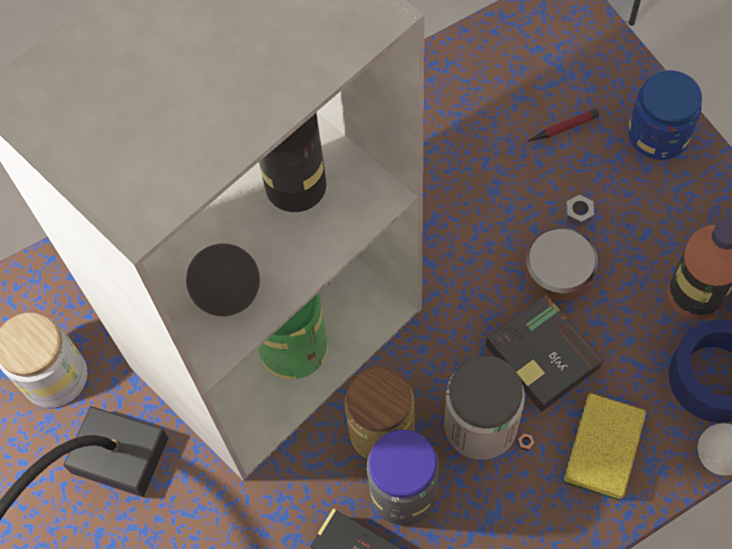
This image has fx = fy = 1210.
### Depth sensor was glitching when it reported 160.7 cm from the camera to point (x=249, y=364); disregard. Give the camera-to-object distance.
~141.5 cm

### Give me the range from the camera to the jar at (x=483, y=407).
~125.7 cm

